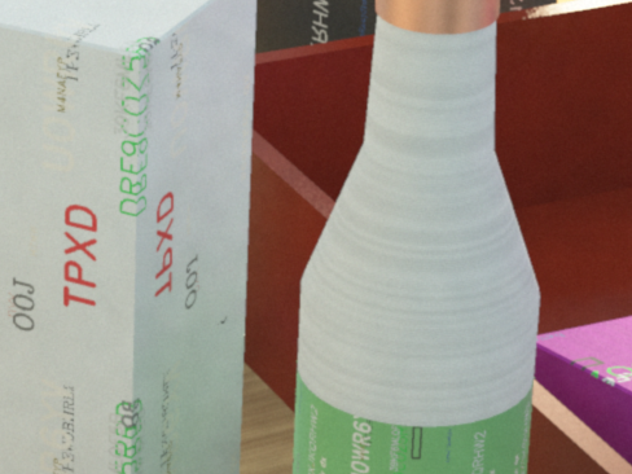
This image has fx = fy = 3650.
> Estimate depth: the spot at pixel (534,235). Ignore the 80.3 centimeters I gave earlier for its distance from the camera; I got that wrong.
Estimated at 125.9 centimeters.
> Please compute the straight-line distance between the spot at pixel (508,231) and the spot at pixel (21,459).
Roughly 15.7 centimeters in a straight line.
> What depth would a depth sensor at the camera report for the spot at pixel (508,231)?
It's roughly 90.5 centimeters from the lens.
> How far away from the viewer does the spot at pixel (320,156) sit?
The spot at pixel (320,156) sits about 122.9 centimeters away.
